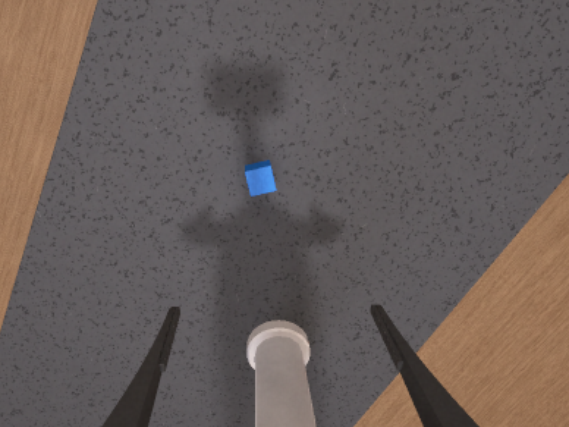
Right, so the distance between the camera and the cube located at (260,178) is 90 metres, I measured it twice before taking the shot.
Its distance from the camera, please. 90 metres can't be right. It looks like about 0.413 metres.
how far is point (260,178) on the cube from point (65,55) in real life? Approximately 0.894 metres
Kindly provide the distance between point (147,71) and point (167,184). Approximately 0.127 metres
